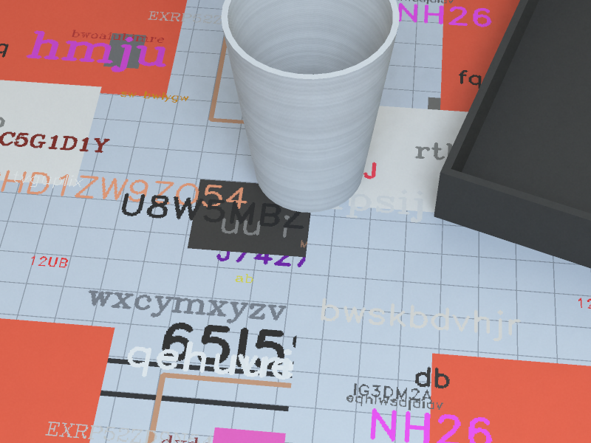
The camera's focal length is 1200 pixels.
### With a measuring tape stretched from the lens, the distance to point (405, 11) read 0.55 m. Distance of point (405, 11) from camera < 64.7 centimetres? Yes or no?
yes

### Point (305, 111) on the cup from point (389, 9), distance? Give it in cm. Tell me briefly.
I get 4.9 centimetres.

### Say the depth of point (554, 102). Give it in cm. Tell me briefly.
That's 51.2 centimetres.

